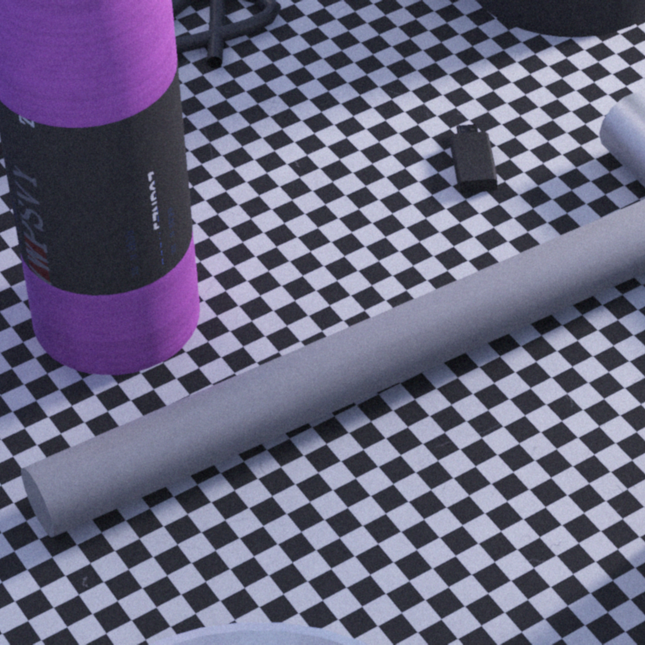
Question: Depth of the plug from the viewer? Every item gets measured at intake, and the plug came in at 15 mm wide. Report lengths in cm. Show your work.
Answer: Real size ≈ 1.5 cm, as given
Edges: (454, 162), (492, 154)
Size in the image = √((492 - 454)² + (162 - 154)²) = 39 px
Focal length ≈ 2220 px
Depth = focal length · real size / size in the image = 2220 · 1.5 / 39 = 85.4 cm
